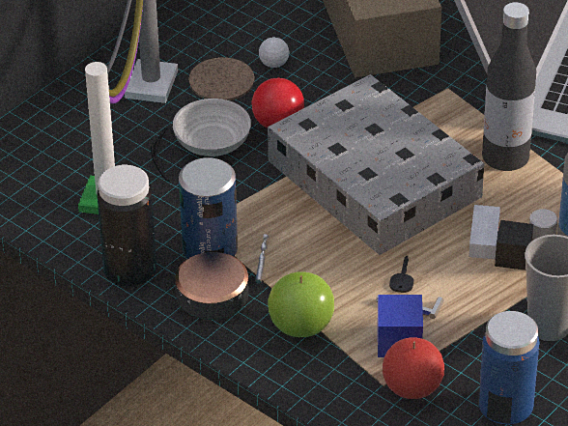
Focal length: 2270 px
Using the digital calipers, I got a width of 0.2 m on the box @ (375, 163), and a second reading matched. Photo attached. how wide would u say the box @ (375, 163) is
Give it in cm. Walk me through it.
True size ~ 20.0 cm, as given
There's nothing to calculate: the width is 20.0 cm.
